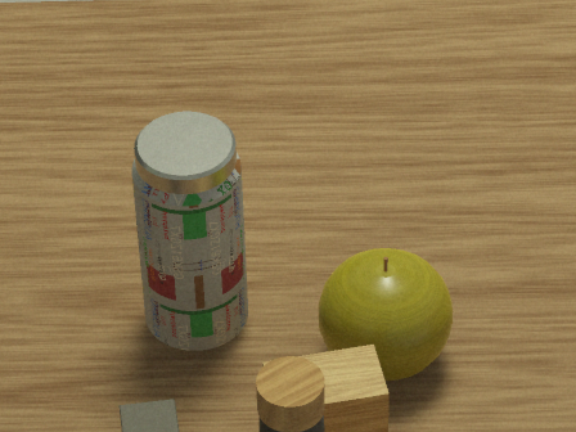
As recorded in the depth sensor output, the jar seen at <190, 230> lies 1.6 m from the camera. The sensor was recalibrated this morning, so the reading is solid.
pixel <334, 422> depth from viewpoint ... 1.6 m
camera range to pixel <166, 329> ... 1.7 m
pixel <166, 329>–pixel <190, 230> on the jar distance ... 0.1 m
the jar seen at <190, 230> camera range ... 1.6 m
